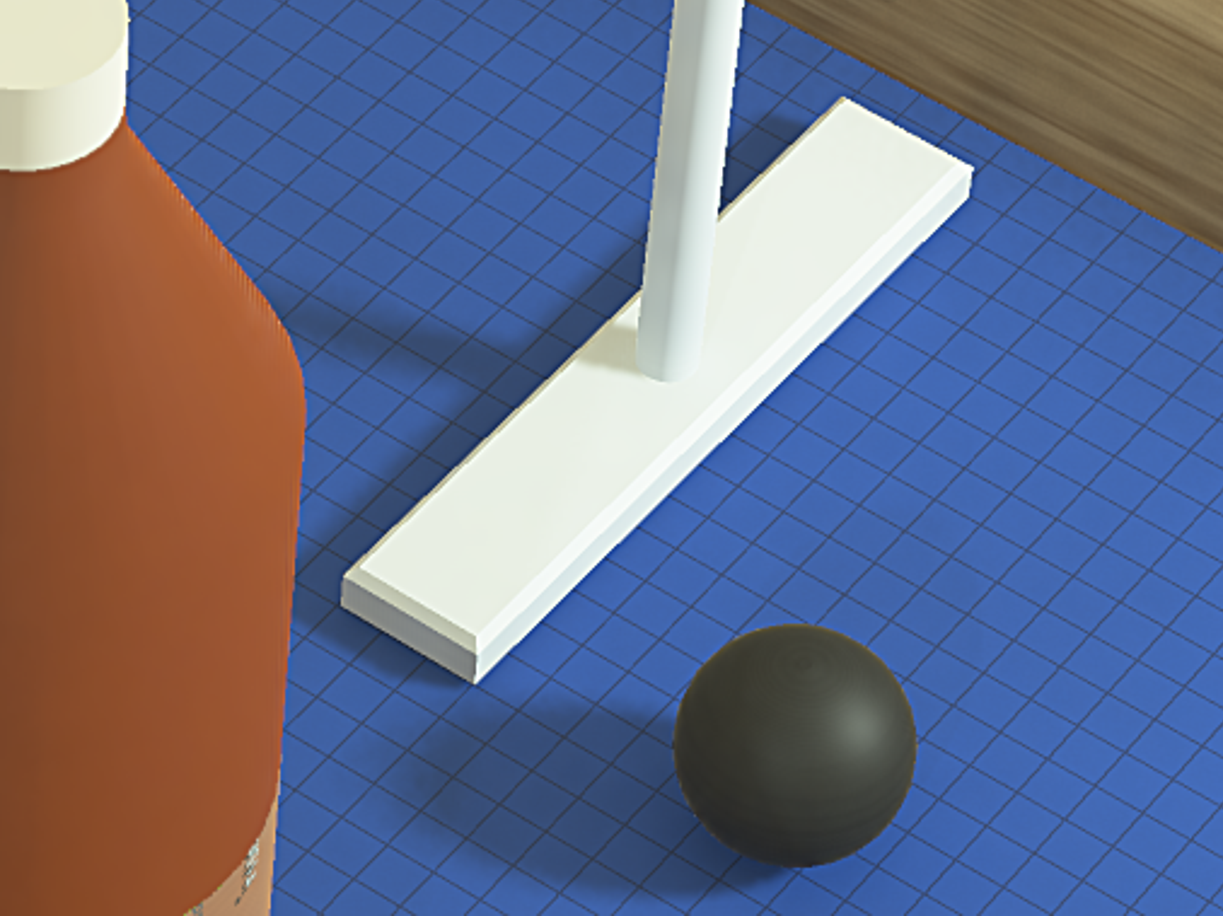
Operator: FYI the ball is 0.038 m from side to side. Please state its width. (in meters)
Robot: 0.038 m
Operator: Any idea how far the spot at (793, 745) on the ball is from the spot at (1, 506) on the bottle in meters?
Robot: 0.261 m
